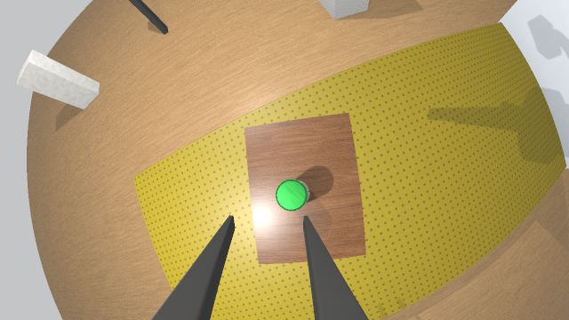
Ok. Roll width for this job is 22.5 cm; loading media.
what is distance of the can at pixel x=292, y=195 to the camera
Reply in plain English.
The range from the camera to the can at pixel x=292, y=195 is 44.6 cm.
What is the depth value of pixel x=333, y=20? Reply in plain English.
The depth of pixel x=333, y=20 is 140.4 cm.
